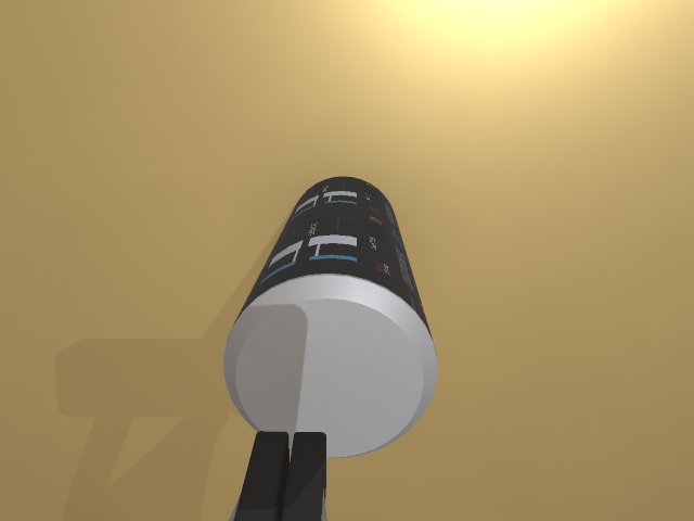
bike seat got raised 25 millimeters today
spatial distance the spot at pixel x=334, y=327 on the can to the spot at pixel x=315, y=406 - 22 millimeters.
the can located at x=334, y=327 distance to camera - 105 millimeters.
